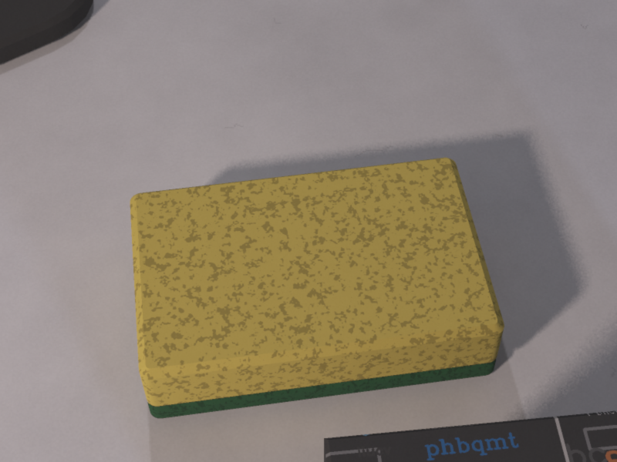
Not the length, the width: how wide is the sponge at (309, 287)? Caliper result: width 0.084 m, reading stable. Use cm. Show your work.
True size = 8.4 cm, as given
Answer: 8.4 cm
